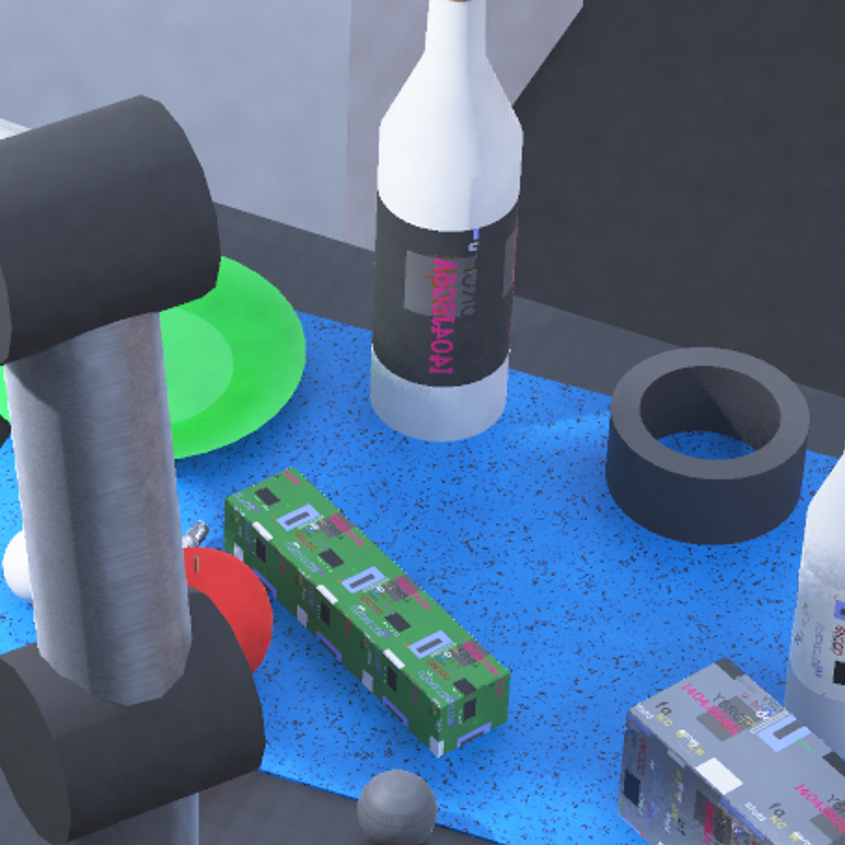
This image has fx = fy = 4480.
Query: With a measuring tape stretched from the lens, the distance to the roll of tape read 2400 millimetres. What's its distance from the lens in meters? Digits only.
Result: 2.4
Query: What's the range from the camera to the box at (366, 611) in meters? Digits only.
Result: 2.34
